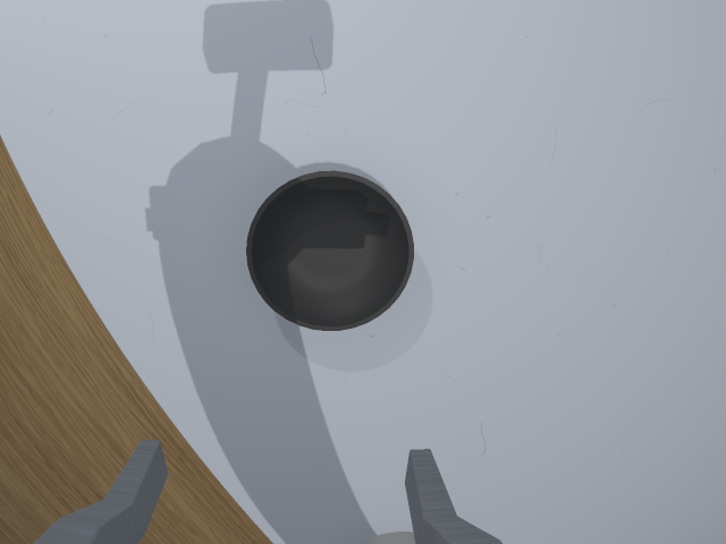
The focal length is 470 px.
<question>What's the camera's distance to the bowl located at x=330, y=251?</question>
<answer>about 10.9 in</answer>
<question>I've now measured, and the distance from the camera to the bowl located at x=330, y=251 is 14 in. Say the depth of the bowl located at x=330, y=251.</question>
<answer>14 in</answer>
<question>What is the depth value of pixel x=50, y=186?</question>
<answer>about 12.8 in</answer>
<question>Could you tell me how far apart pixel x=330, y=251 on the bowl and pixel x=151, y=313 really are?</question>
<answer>about 6.4 in</answer>
